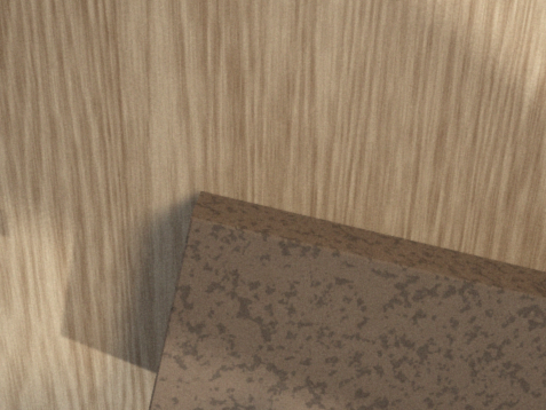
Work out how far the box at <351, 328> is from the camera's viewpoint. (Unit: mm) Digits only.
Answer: 167
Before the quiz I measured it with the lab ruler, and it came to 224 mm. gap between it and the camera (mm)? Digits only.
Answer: 224
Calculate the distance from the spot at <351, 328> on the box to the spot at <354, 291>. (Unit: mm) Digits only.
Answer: 19
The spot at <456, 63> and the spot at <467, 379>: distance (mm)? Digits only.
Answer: 157
